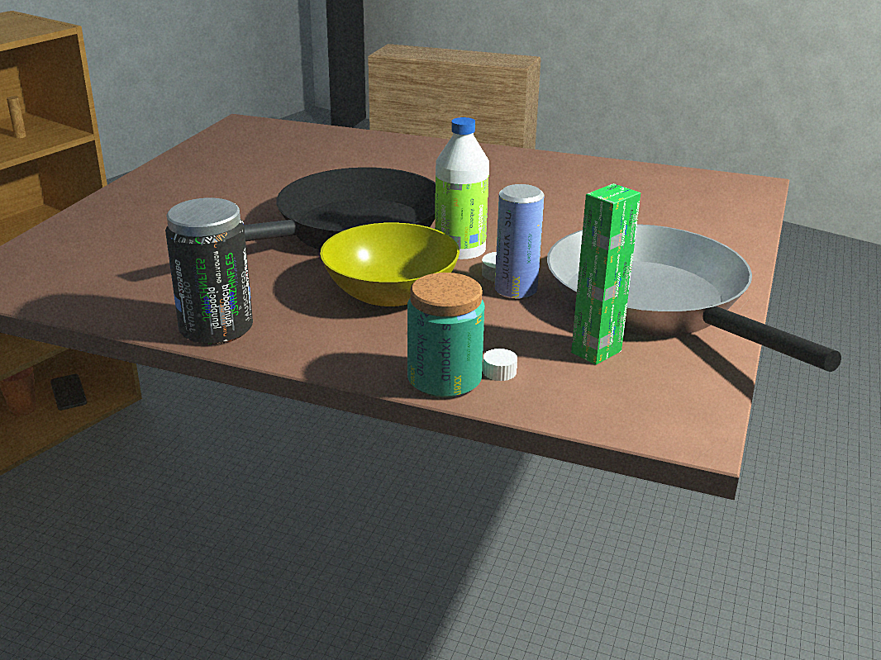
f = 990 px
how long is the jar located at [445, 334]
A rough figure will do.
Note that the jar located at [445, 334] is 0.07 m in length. 0.07 m
